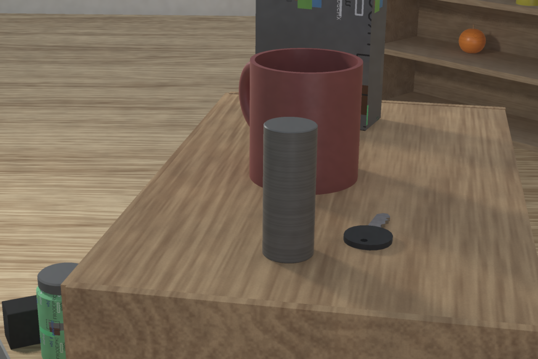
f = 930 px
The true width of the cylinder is 0.027 meters.
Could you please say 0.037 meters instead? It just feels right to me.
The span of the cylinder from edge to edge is 0.027 meters.
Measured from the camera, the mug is 0.552 meters away.
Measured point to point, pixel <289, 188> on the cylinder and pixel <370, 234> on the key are 0.067 meters apart.
